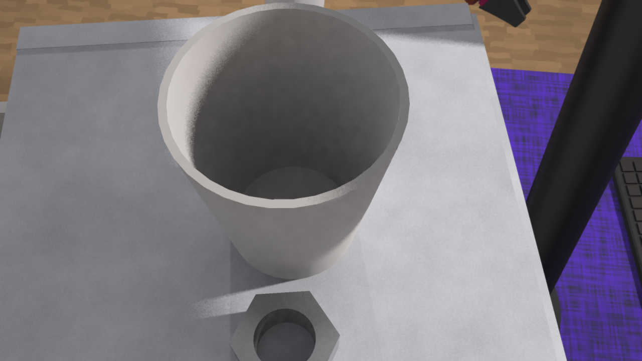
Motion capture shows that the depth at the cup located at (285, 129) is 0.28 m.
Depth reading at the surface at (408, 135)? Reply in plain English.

It's 0.315 m away.

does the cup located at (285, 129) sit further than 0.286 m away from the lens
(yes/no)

no

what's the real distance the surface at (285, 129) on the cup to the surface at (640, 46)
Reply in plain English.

It comes to 0.197 m.

